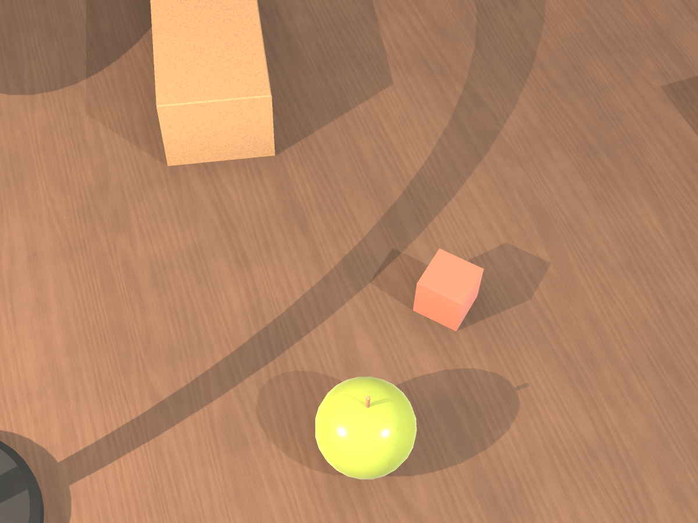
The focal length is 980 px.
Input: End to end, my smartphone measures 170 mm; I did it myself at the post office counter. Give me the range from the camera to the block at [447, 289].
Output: roughly 634 mm
